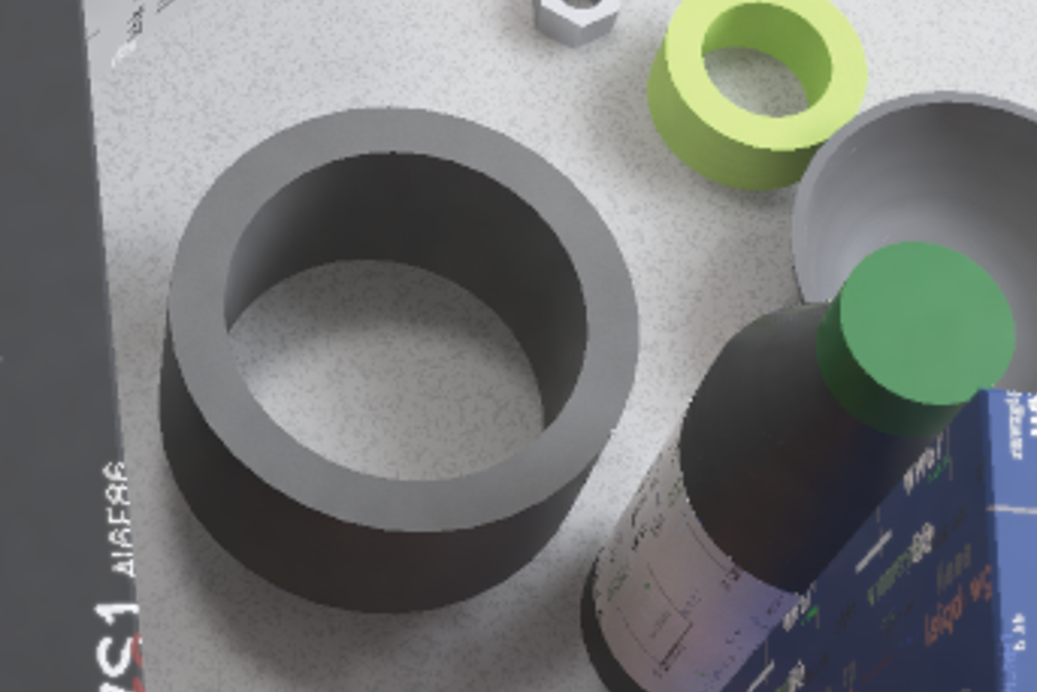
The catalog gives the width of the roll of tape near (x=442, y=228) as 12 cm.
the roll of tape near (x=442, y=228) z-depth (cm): 66
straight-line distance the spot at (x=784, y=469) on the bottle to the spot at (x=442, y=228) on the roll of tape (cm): 18
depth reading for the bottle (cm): 52
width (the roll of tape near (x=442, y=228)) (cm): 12
